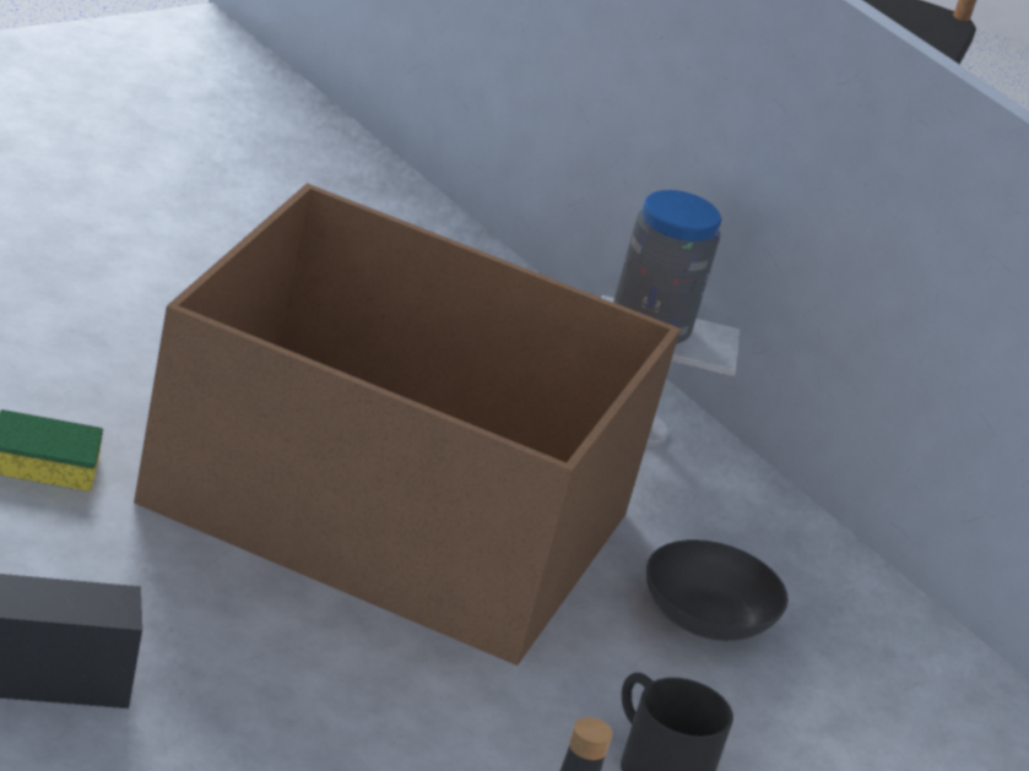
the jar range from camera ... 2.75 meters
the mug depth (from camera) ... 2.39 meters
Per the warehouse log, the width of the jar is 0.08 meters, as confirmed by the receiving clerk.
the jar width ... 0.08 meters
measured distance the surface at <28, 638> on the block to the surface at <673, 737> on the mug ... 0.53 meters
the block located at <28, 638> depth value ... 2.22 meters
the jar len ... 0.12 meters
